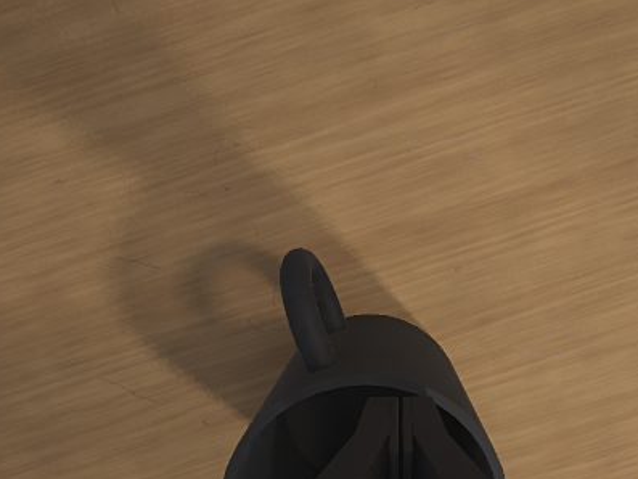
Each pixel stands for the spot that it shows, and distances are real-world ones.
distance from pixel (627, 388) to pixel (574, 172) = 104 millimeters
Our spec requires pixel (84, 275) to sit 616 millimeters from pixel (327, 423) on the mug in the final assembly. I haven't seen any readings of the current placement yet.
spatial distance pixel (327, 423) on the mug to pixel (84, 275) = 126 millimeters
